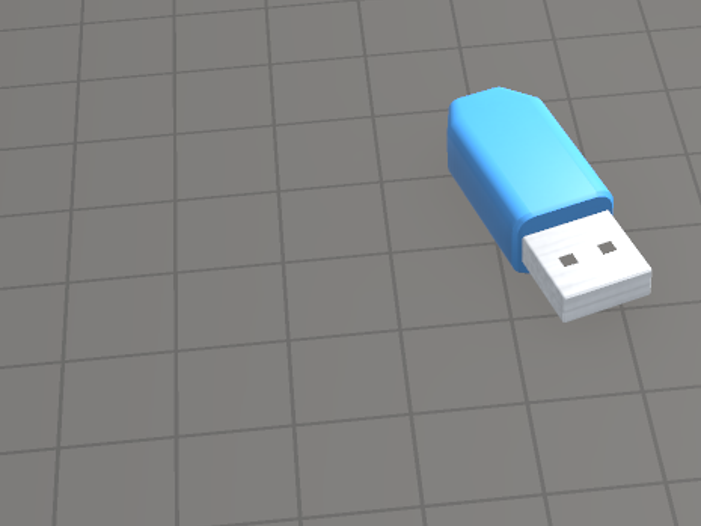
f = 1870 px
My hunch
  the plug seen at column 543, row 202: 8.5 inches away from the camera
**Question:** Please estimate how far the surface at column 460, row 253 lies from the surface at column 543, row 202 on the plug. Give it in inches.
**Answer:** I'd say 0.6 inches.

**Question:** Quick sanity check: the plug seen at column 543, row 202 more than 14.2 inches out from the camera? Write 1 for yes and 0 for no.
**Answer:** 0

